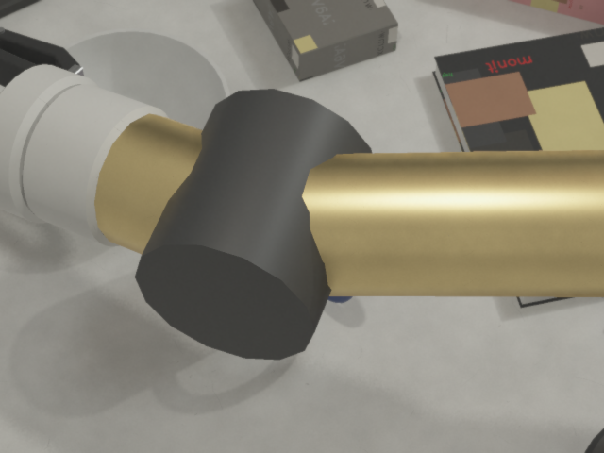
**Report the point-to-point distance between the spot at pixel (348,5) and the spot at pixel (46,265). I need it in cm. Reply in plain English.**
Measured point to point, the spot at pixel (348,5) and the spot at pixel (46,265) are 28.5 centimetres apart.

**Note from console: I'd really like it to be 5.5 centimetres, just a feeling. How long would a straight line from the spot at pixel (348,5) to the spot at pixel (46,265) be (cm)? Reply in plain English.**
In the real scene, the spot at pixel (348,5) and the spot at pixel (46,265) are separated by 28.5 centimetres, point to point.

